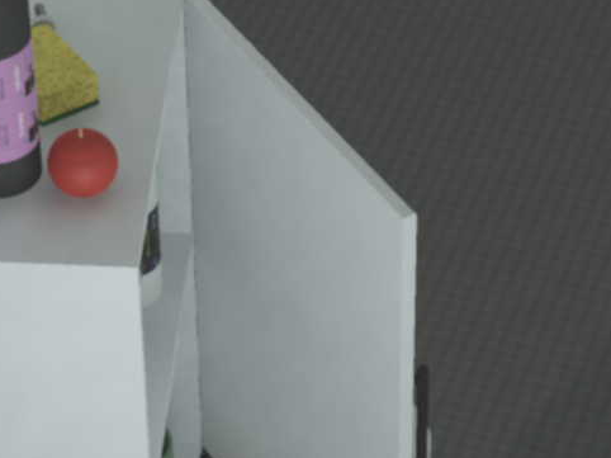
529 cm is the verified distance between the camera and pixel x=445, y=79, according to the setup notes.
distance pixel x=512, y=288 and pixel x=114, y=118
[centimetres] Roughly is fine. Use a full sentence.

Measured in 3D, the distance from pixel x=512, y=288 to pixel x=114, y=118 is 213 cm.

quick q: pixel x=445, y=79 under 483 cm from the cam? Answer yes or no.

No.

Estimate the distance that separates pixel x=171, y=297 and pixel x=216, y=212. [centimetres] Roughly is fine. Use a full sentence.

The segment joining pixel x=171, y=297 and pixel x=216, y=212 has a length of 9 cm.

